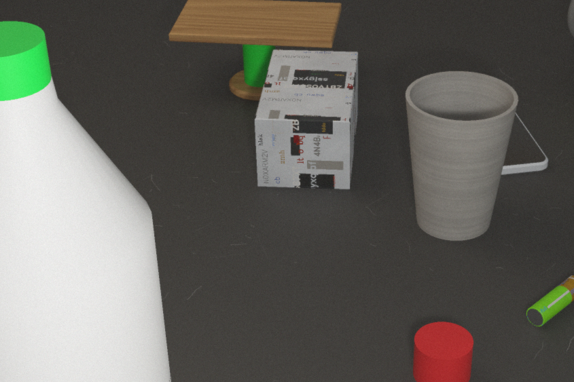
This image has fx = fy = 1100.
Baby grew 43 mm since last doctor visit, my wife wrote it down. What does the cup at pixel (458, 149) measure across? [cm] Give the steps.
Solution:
Depth ≈ 79.1 cm
Edge pixels: (411, 159), (506, 151)
Apparent span = √((506 − 411)² + (159 − 151)²) = 95 px
True span = depth × apparent span / focal length = 79.1 × 95 / 1100 = 6.8 cm
